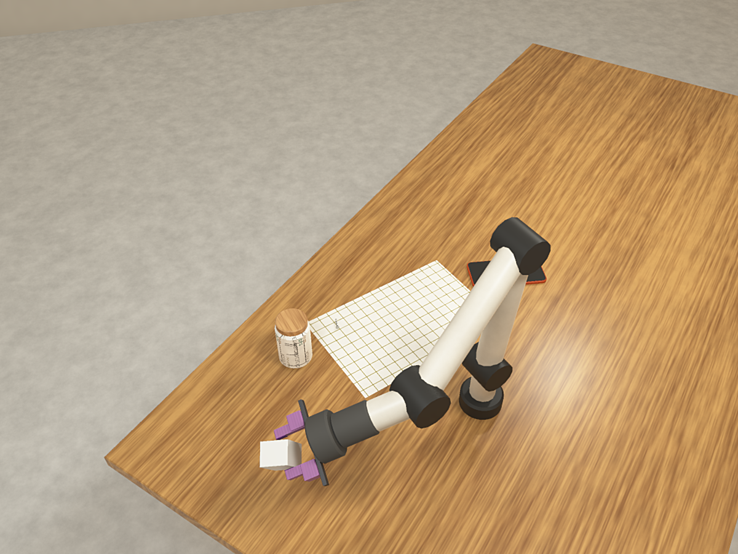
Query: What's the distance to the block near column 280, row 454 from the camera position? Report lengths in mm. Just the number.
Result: 934
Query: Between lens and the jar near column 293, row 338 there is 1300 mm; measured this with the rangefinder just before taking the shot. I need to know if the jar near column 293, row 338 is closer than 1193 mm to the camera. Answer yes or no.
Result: No.
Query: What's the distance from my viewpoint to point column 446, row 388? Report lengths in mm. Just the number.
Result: 1329
